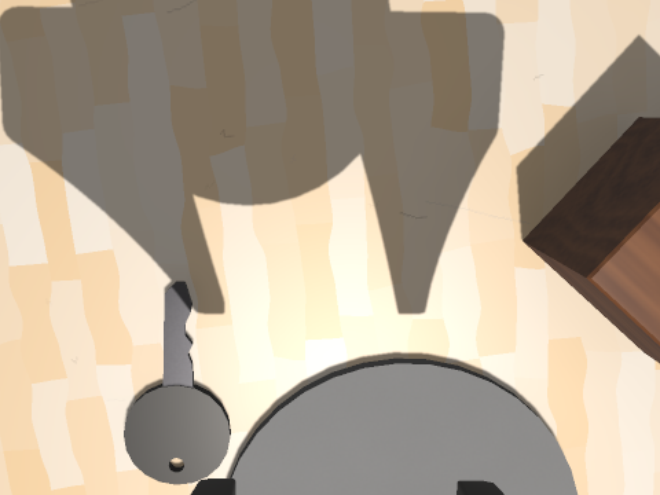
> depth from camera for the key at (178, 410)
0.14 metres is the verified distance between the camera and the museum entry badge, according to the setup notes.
0.188 metres
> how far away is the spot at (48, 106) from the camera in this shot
0.175 metres
